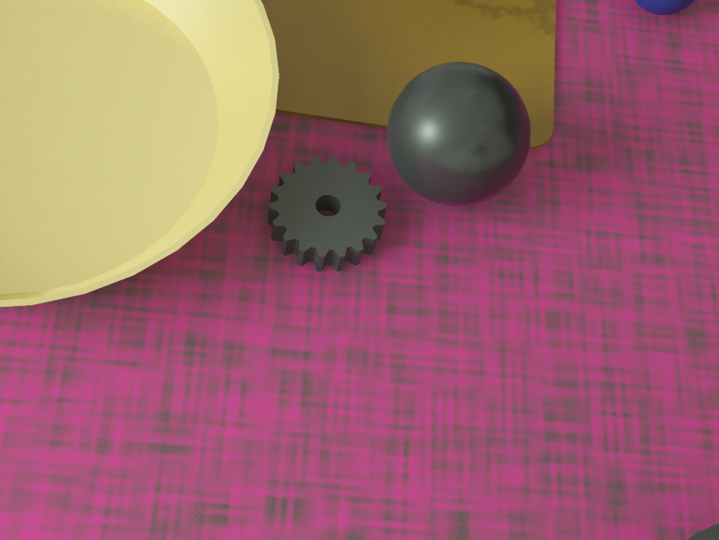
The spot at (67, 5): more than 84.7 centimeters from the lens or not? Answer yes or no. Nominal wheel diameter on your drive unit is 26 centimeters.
no
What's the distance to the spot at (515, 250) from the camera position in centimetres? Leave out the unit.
56.1
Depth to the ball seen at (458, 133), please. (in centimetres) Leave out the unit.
51.1
